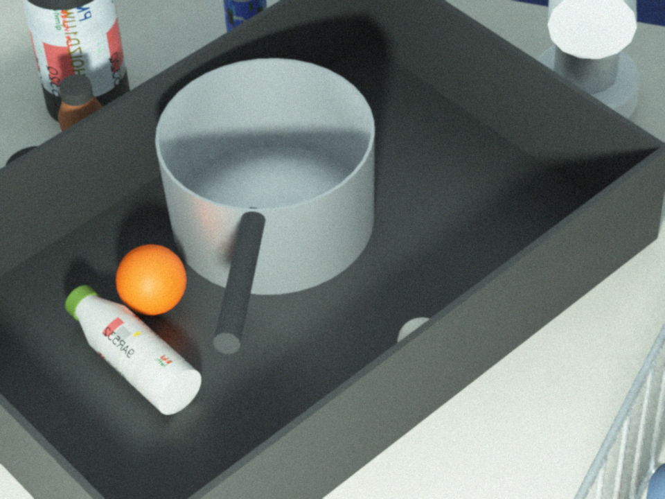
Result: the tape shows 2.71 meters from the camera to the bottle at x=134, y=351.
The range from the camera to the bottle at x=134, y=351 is 2.71 meters.
